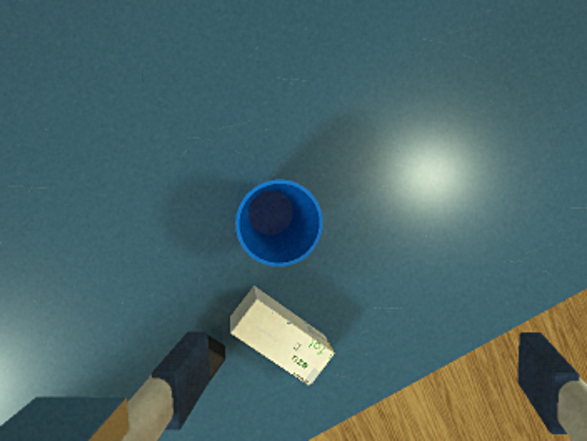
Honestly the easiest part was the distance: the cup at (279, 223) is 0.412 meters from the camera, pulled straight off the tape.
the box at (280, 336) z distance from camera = 0.382 meters
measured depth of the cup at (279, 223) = 0.412 meters
